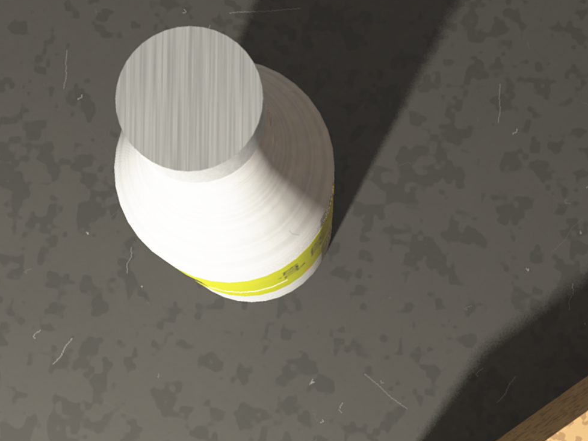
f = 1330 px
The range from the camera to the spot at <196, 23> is 50.8 cm.
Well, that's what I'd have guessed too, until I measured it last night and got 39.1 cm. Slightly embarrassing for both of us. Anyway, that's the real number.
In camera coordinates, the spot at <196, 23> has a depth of 39.1 cm.
